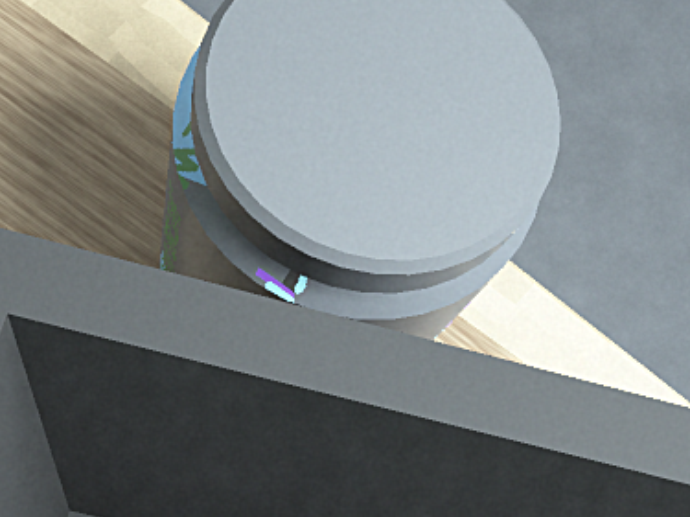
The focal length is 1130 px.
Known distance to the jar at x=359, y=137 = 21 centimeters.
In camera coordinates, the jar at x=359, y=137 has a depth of 21 centimeters.
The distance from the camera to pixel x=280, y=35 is 21 centimeters.
